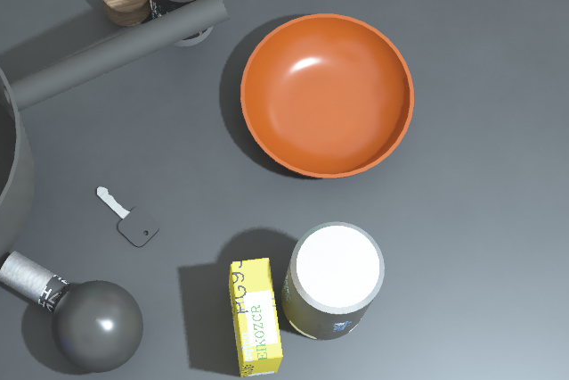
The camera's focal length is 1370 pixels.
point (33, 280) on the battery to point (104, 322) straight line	8.2 cm
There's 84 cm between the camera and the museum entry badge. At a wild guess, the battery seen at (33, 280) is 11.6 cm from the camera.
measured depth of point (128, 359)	102.2 cm
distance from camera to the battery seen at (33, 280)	104.3 cm
